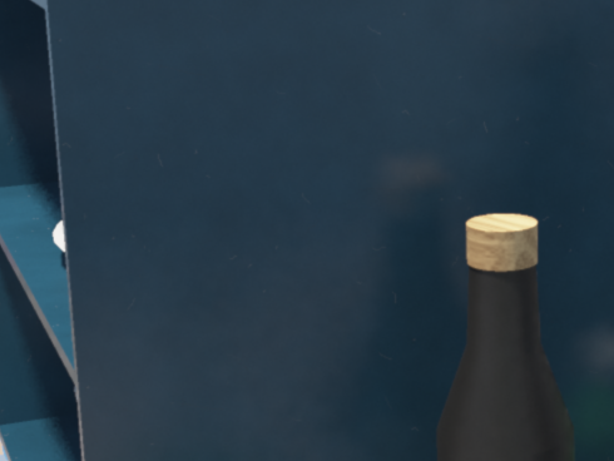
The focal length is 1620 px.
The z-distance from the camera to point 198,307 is 27.9 in.
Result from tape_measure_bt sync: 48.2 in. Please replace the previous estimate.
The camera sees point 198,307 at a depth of 48.2 in.
